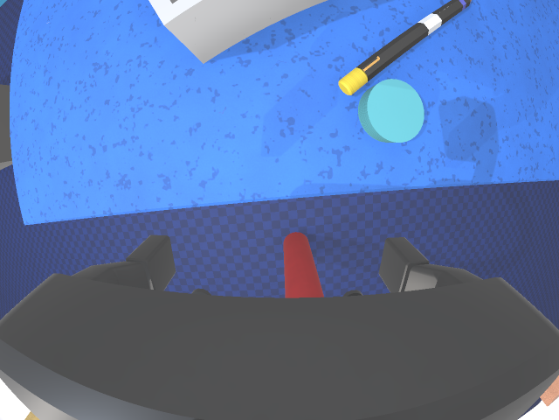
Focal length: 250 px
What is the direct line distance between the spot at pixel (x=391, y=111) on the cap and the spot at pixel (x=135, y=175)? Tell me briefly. 147 mm
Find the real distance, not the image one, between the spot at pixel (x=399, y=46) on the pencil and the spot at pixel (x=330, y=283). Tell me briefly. 914 mm or so.
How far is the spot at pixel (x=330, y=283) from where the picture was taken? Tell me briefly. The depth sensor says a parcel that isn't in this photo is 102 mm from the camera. The spot at pixel (x=330, y=283) sits about 932 mm away.
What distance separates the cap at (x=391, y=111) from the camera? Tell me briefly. I'd say 111 mm.
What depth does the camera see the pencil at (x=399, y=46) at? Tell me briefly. About 107 mm.
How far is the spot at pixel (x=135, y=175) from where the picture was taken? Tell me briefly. 134 mm.
